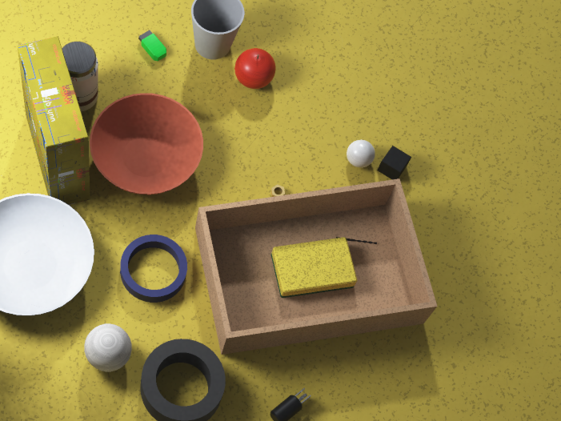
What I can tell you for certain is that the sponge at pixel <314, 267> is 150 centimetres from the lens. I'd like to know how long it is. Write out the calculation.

Distance = 150.0 cm (as stated)
Endpoints: (275, 272), (352, 261)
Apparent size = √((352 - 275)² + (272 - 261)²) = 78 px
Focal length ≈ 1150 px
Actual size = distance · apparent size / focal length = 150.0 · 78 / 1150 = 10.2 cm
